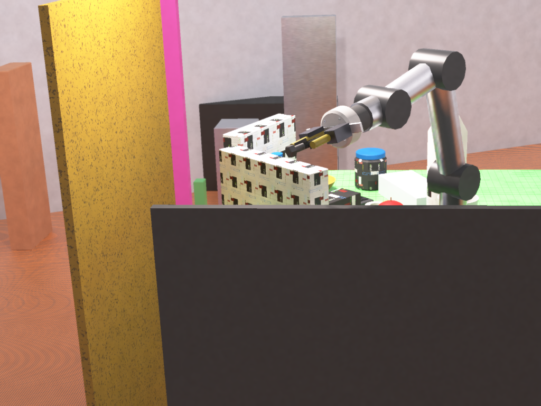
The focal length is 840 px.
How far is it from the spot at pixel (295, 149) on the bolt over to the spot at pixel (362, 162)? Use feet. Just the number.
2.9

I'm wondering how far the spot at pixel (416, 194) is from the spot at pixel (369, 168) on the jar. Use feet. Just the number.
0.7

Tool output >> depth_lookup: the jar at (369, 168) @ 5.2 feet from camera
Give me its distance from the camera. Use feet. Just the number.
5.2

